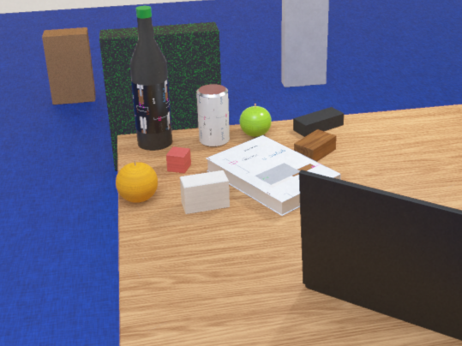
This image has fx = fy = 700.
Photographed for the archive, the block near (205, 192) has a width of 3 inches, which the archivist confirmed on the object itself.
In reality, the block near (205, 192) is 3 inches wide.
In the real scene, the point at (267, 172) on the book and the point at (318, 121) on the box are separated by 9 inches, point to point.
